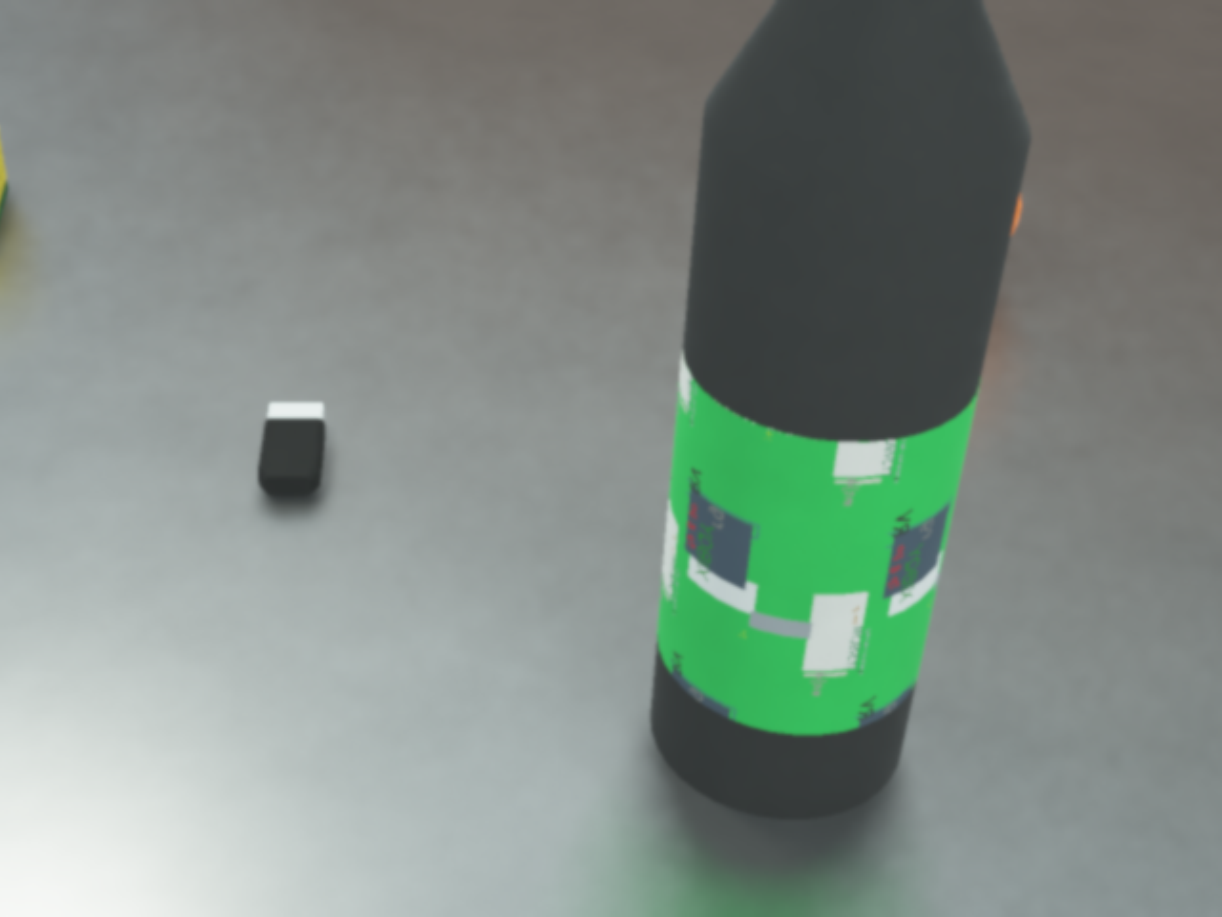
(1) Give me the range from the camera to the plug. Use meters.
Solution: 0.727
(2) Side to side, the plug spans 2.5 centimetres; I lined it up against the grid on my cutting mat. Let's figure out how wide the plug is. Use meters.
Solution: 0.025
